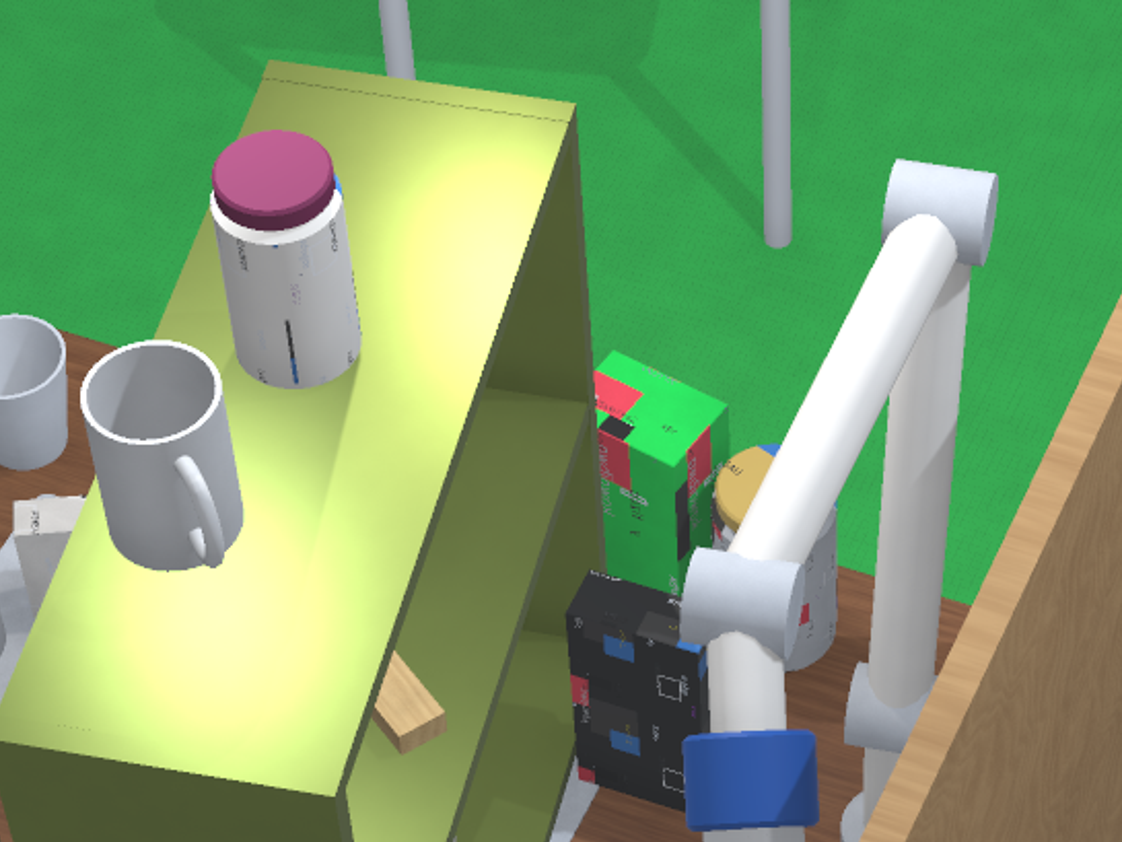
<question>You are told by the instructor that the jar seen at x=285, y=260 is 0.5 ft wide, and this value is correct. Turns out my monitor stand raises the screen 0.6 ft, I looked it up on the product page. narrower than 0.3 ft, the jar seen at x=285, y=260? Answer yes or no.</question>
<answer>no</answer>
